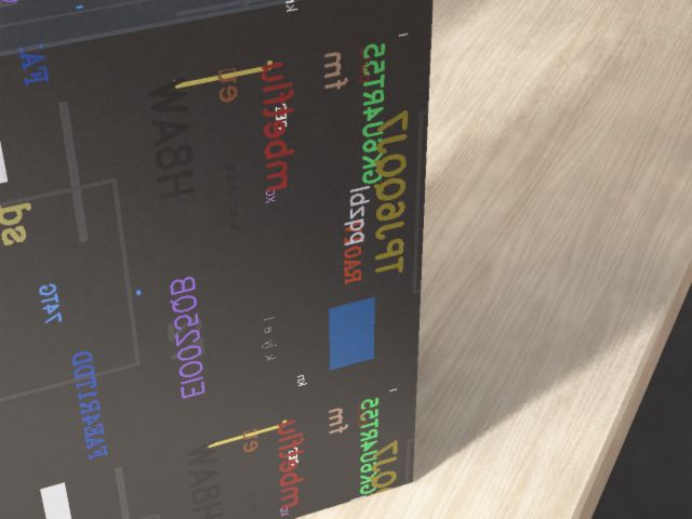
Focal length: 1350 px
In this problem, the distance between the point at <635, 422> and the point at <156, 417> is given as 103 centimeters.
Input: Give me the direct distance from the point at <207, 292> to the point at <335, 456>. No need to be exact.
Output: approximately 11 centimeters
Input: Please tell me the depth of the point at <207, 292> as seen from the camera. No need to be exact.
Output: approximately 45 centimeters
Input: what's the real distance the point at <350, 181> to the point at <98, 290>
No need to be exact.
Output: approximately 9 centimeters
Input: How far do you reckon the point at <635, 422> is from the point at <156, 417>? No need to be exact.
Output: 103 centimeters
